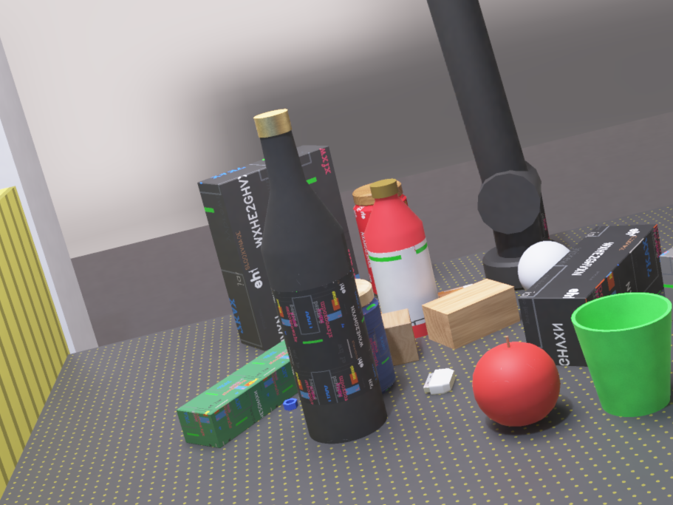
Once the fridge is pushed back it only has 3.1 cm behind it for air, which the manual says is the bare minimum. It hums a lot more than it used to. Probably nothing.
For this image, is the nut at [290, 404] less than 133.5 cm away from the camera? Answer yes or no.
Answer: yes
